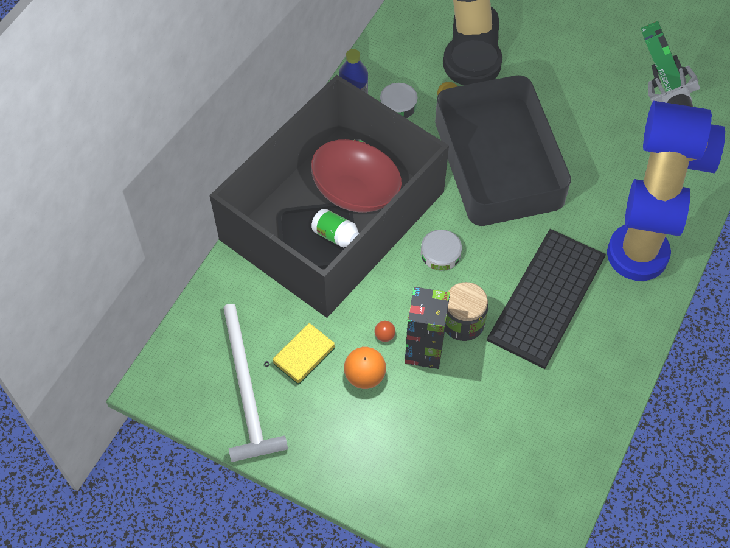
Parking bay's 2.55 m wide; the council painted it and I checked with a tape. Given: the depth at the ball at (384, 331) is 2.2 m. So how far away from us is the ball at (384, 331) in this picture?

2.2 m

